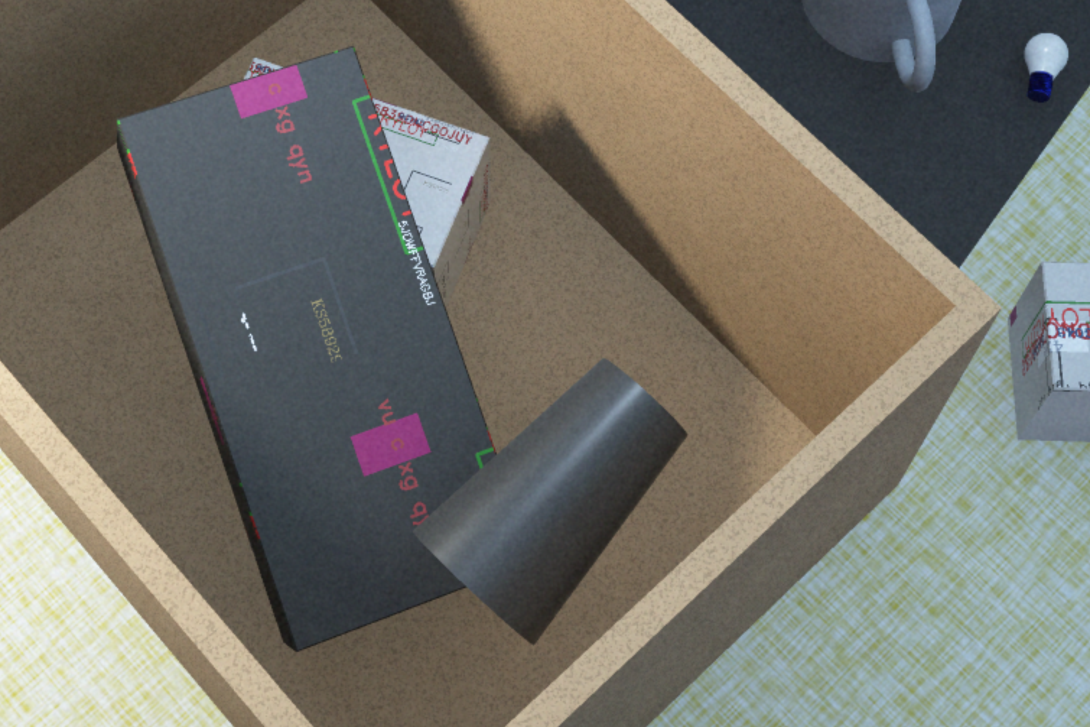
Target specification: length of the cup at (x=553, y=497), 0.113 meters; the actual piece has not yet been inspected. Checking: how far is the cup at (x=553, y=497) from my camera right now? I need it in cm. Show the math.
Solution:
True size ≈ 10.4 cm
Opposite edges: (471, 590), (651, 397)
Apparent size = √((651 − 471)² + (590 − 397)²) = 264 px
Focal length ≈ 2040 px
Distance = focal length × true size ÷ apparent size = 2040 × 10.4 ÷ 264 = 80.4 cm
